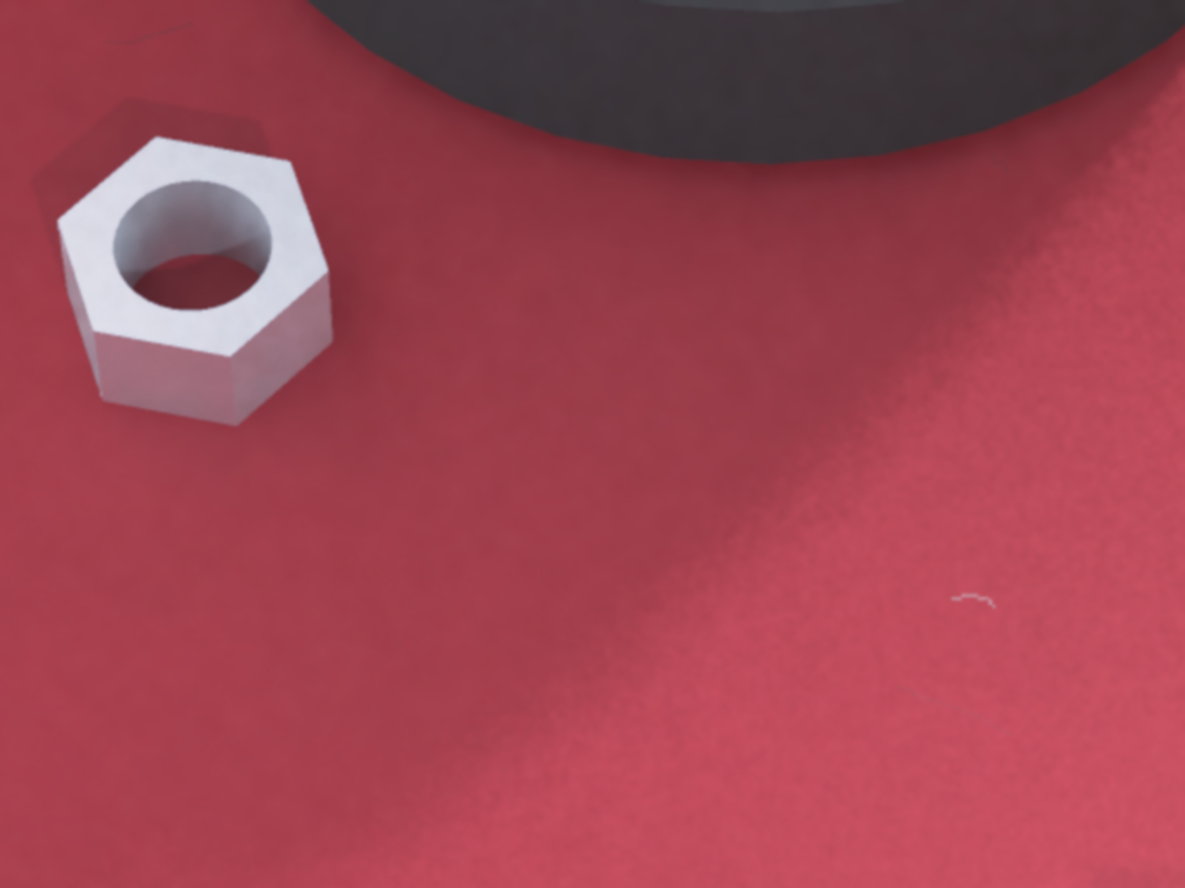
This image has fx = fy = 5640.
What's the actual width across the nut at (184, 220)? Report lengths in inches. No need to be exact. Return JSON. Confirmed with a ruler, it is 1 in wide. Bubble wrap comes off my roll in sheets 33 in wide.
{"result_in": 1}
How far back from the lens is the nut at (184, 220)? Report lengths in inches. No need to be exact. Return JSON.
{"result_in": 23}
